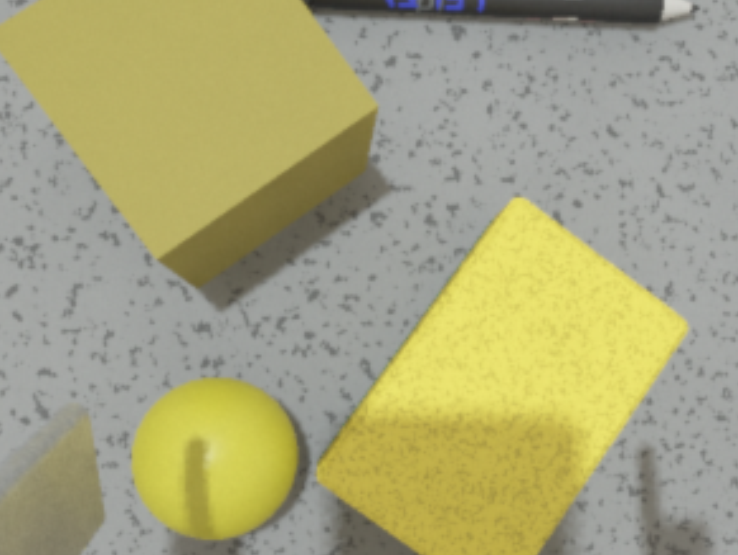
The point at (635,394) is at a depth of 209 mm.
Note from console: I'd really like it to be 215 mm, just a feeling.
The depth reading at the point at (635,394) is 209 mm.
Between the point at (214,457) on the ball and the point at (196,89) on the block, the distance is 80 mm.
